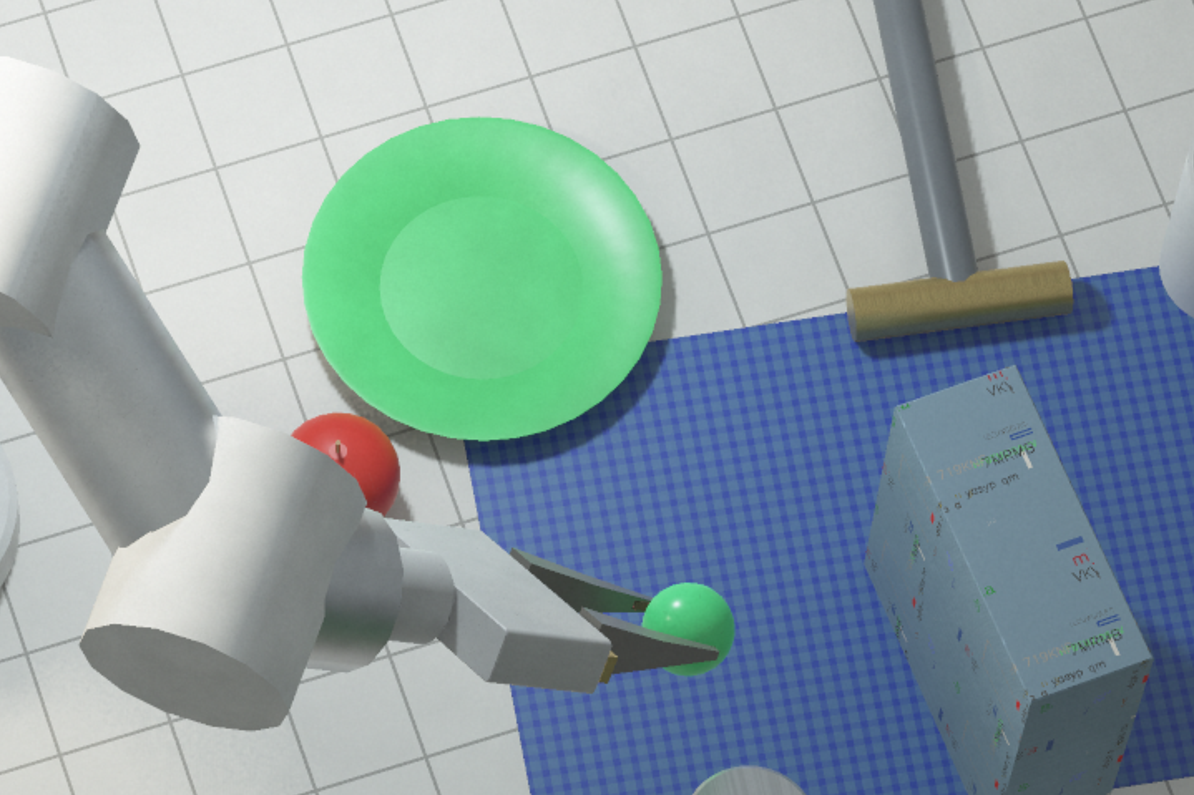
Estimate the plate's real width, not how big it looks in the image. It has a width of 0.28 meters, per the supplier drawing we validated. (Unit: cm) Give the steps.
Actual size: about 28.0 cm (your figure)
So the width is 28.0 cm.
